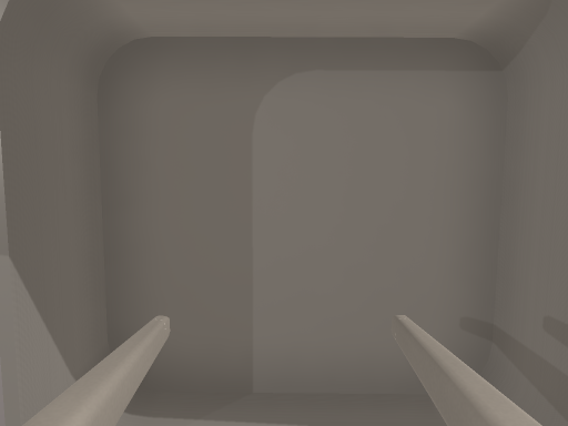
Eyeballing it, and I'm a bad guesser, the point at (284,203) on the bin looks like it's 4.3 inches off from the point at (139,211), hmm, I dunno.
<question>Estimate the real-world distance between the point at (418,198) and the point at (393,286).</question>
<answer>2.3 inches.</answer>
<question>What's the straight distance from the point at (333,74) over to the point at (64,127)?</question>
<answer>6.1 inches.</answer>
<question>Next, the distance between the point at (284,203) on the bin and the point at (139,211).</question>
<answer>3.6 inches.</answer>
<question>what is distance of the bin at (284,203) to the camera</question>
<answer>9.9 inches.</answer>
